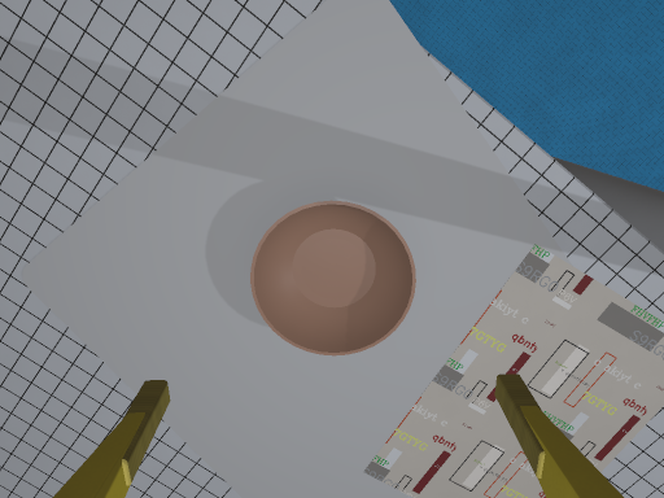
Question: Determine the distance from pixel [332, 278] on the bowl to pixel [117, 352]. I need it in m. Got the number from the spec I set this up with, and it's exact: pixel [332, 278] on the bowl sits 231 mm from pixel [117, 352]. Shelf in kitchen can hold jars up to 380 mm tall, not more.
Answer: 0.231 meters

